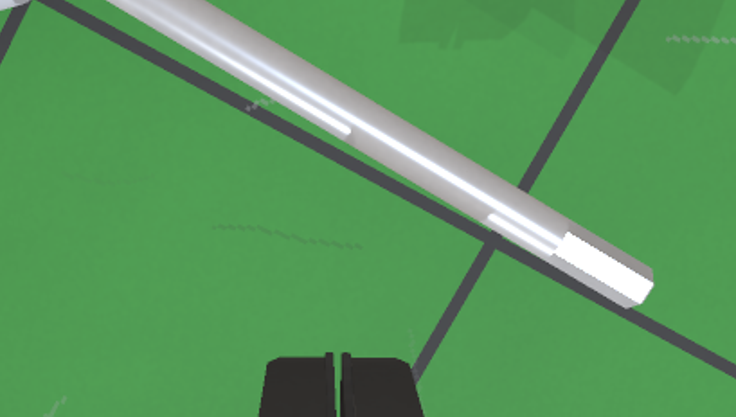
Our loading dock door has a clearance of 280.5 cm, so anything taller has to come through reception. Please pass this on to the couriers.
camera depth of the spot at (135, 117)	9.3 cm
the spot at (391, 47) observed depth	9.4 cm
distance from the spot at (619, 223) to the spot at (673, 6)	2.3 cm
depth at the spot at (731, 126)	9.8 cm
